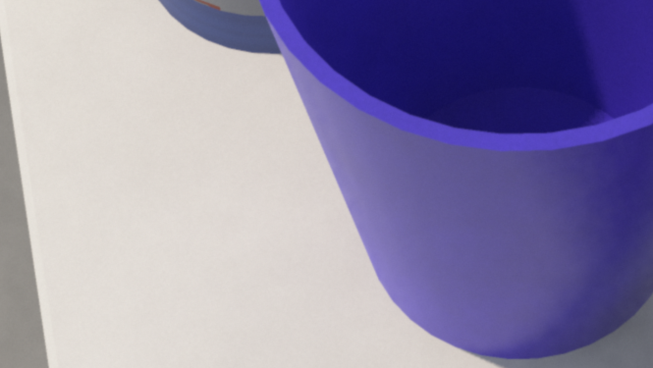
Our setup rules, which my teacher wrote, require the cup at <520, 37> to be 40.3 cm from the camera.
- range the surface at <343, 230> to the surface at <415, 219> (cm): 7.8
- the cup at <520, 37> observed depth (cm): 46.8
